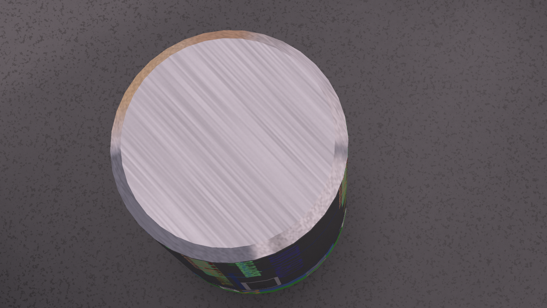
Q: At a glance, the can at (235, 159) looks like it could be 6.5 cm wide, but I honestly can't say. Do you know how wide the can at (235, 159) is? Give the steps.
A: Distance from the camera ≈ 33.8 cm
Endpoints: (111, 158), (347, 165)
Size in the image = √((347 - 111)² + (165 - 158)²) = 236 px
Focal length ≈ 1100 px
Actual size = distance from the camera × size in the image / focal length = 33.8 × 236 / 1100 = 7.3 cm
